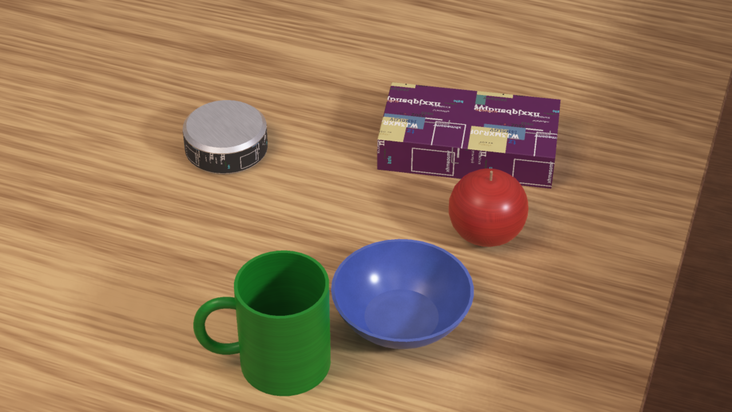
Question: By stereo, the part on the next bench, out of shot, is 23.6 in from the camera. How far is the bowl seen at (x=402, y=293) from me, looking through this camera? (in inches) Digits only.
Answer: 48.5

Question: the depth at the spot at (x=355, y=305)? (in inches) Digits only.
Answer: 47.6

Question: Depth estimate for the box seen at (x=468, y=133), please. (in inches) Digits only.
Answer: 52.9

